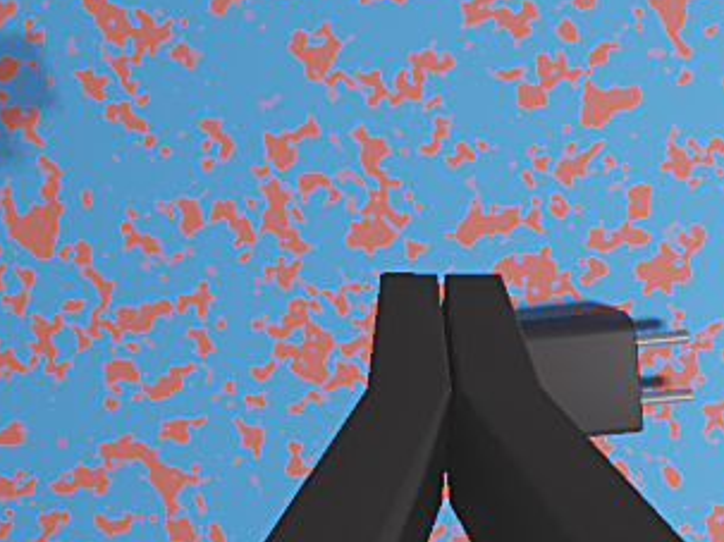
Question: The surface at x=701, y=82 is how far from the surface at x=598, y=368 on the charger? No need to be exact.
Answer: 9cm

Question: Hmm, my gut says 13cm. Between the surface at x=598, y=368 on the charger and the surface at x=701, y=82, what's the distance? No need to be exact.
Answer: ~9cm

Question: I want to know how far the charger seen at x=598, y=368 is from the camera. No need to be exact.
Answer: That's 29cm.

